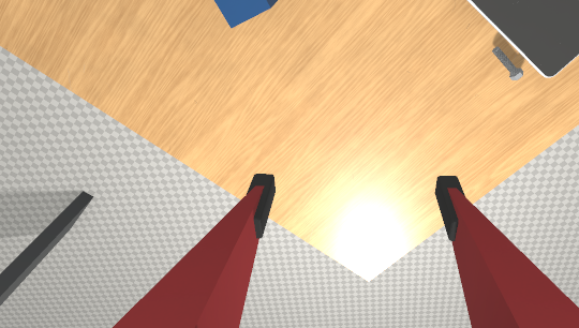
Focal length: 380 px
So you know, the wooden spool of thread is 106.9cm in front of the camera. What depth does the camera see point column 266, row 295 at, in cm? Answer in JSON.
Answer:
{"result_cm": 186}
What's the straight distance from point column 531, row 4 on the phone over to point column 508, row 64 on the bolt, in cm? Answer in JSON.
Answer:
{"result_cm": 6.1}
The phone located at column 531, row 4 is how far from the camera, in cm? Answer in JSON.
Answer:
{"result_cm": 33.4}
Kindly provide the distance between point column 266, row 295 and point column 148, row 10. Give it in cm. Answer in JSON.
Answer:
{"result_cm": 164.8}
